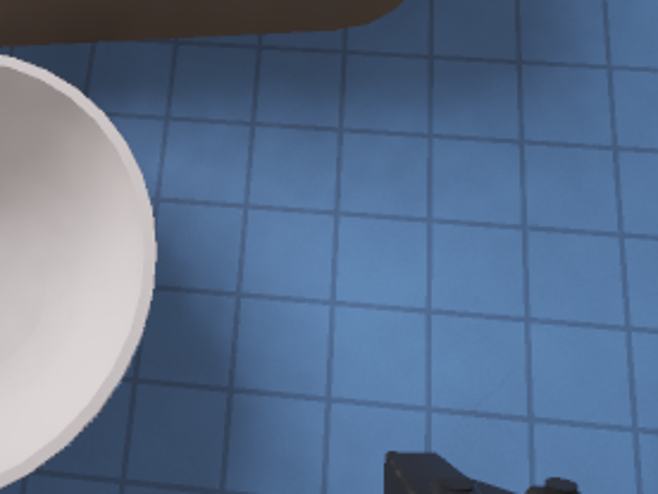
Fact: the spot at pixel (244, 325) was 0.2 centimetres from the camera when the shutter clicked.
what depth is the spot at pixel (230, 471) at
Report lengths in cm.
25.2 centimetres
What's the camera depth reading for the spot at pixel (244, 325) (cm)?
I think there's been a mix-up: it looks like 26.3 centimetres, not 0.2 centimetres.
